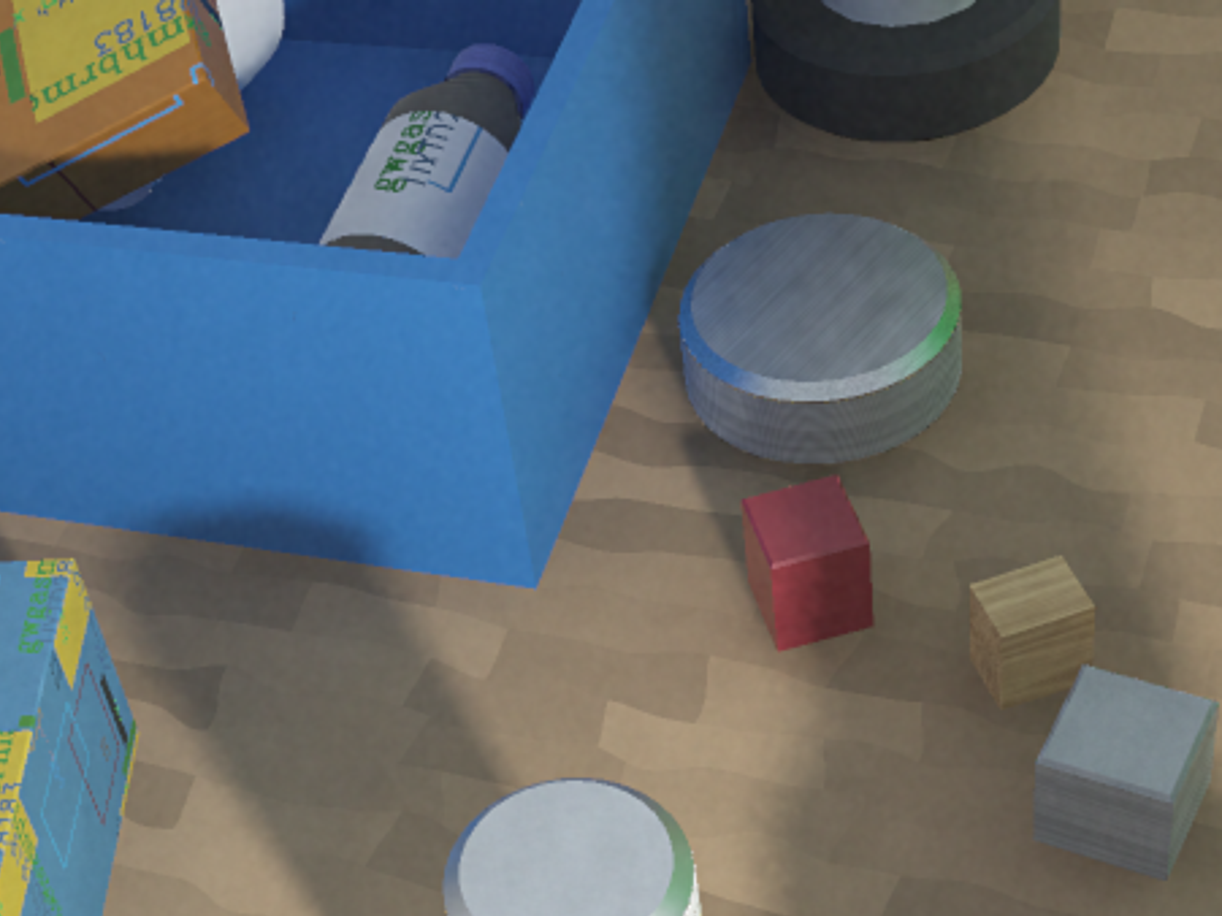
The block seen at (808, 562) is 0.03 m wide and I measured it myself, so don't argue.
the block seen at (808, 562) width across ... 0.03 m
